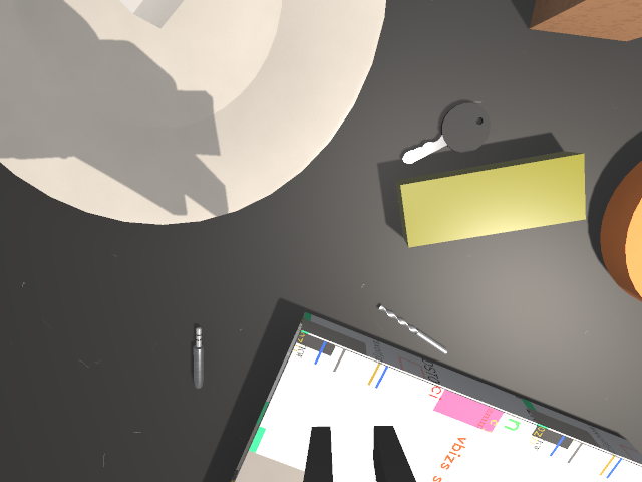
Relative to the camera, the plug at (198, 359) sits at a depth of 289 millimetres.
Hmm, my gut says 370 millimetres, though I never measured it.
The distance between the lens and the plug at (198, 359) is 289 millimetres.
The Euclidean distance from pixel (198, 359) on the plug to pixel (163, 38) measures 200 millimetres.
